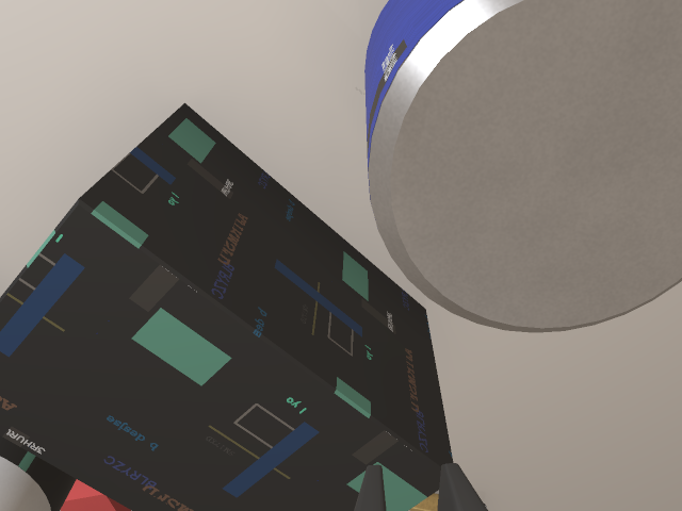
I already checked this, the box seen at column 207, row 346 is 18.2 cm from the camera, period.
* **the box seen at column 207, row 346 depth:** 18.2 cm
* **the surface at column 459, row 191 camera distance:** 13.2 cm
